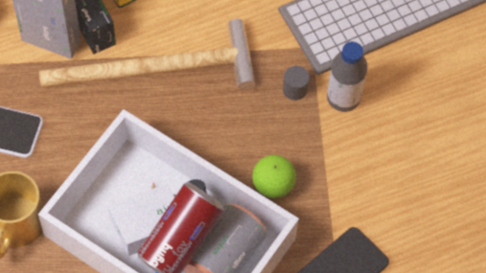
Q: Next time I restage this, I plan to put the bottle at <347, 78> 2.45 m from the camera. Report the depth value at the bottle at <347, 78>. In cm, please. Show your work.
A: Actual size ≈ 5.0 cm
Edges: (331, 73), (365, 80)
Apparent size = √((365 − 331)² + (80 − 73)²) = 35 px
Focal length ≈ 1380 px
Distance = focal length × actual size / apparent size = 1380 × 5.0 / 35 = 197.1 cm
